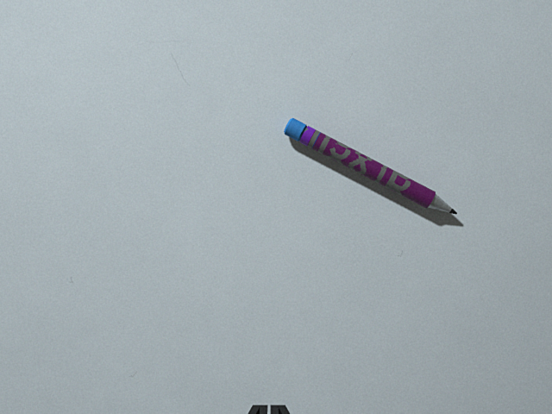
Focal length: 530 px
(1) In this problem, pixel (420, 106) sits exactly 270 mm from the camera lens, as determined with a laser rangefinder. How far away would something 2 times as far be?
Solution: 540 mm.
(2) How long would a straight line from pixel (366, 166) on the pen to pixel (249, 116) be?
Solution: 66 mm.
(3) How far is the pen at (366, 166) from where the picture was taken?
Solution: 264 mm.
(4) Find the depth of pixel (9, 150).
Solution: 290 mm.
